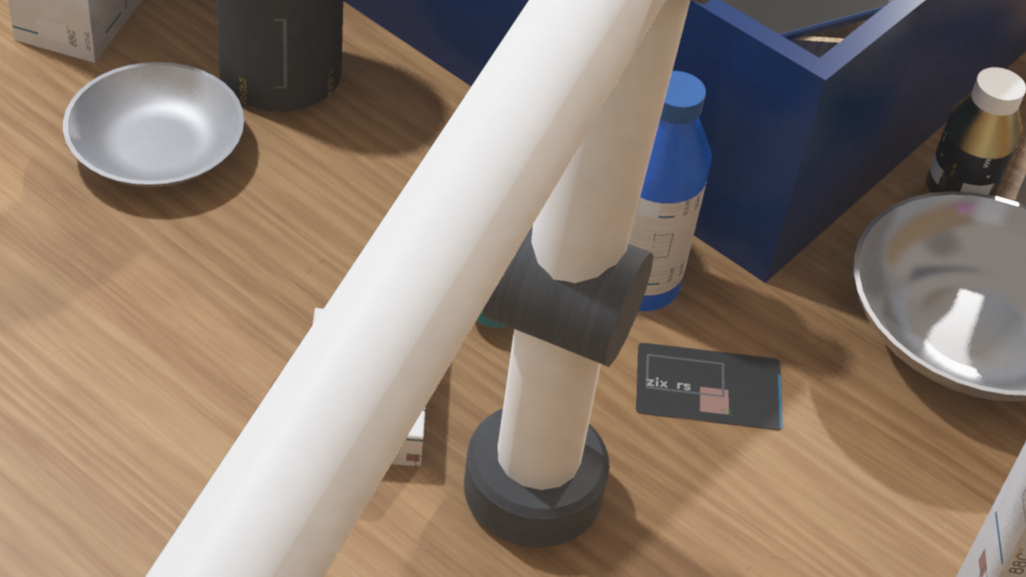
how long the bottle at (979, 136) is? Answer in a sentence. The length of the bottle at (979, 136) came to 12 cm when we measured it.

The span of the bottle at (979, 136) along its longest direction is 12 cm.

